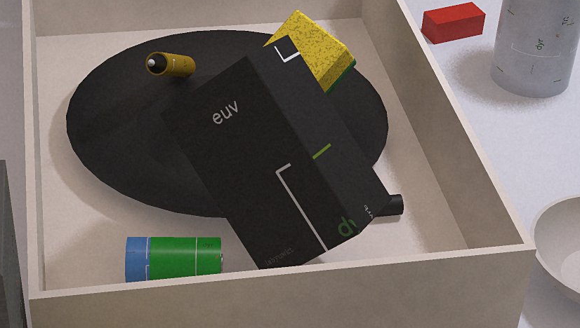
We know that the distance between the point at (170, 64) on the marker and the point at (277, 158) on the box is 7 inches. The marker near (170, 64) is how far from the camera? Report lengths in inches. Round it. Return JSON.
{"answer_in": 33}
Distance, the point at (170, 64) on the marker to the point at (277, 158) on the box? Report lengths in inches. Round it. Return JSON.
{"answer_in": 7}
